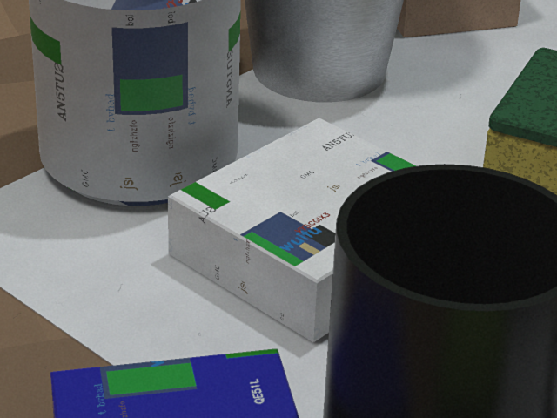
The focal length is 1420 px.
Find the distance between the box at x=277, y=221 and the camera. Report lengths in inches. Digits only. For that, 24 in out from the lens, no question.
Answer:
24
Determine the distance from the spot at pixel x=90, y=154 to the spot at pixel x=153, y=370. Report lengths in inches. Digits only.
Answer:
6.3
